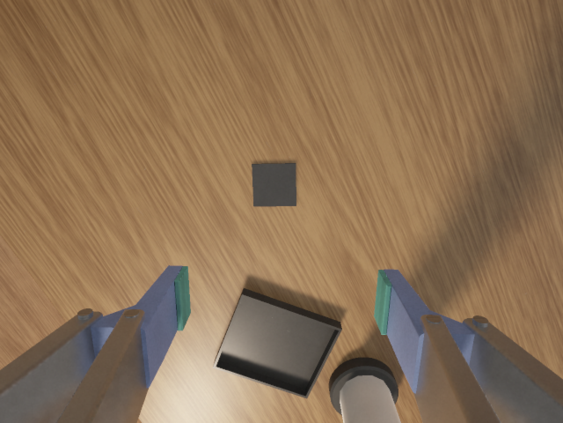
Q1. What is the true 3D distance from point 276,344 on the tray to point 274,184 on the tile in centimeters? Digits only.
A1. 21.3

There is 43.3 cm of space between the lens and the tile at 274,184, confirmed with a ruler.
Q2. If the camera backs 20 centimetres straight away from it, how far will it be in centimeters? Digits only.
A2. 63.3

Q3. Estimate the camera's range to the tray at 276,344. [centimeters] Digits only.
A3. 49.5

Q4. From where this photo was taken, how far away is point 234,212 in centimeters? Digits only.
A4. 44.6

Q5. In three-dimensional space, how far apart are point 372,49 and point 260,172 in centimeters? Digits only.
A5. 17.3

